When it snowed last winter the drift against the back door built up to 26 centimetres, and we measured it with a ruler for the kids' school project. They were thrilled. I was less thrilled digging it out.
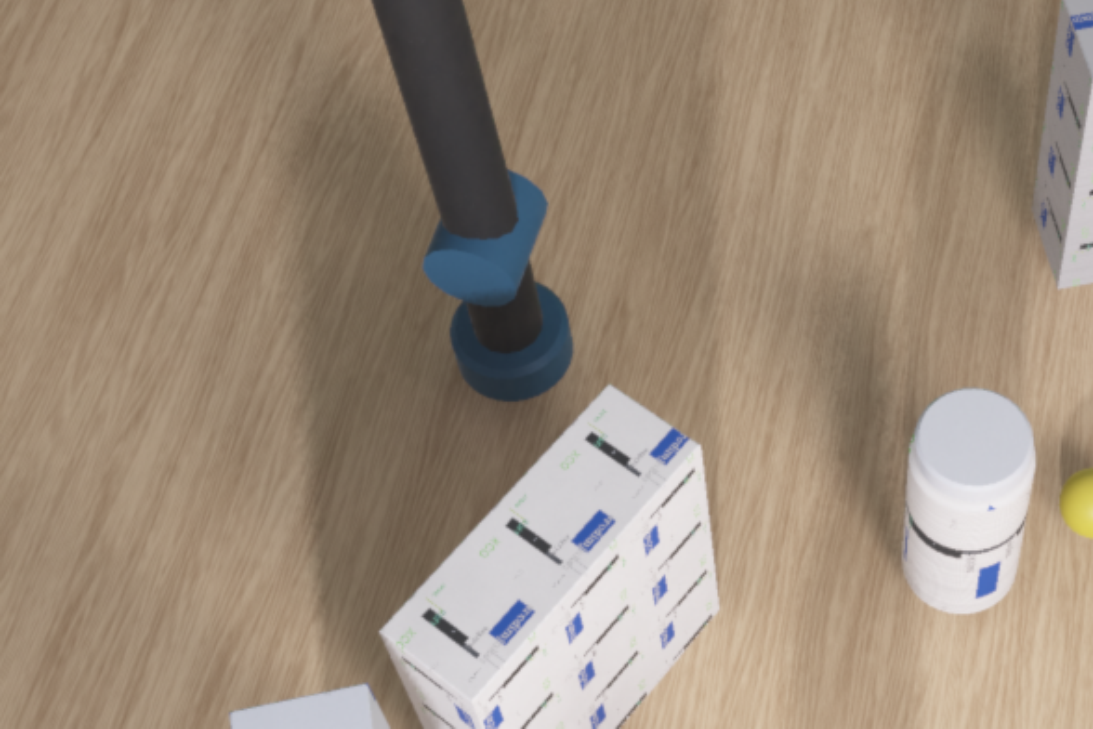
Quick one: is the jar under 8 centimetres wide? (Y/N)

Y

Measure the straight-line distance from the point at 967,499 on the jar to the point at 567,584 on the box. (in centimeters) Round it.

21 centimetres

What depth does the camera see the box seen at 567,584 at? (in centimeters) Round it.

94 centimetres

